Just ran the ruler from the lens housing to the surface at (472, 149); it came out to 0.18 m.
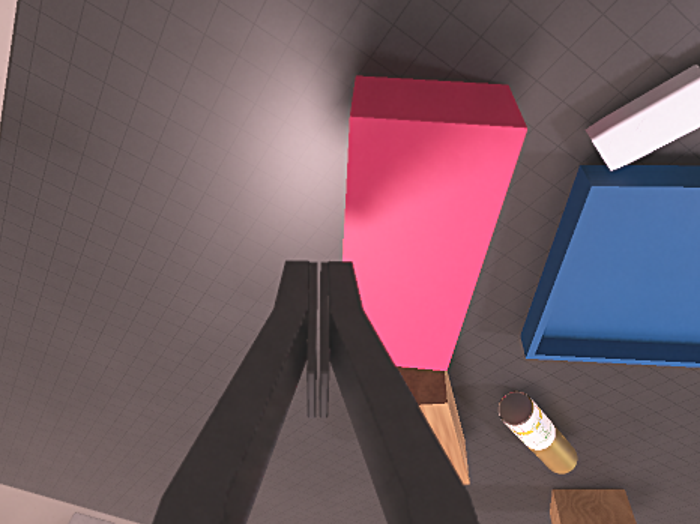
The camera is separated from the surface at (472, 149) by 0.18 m.
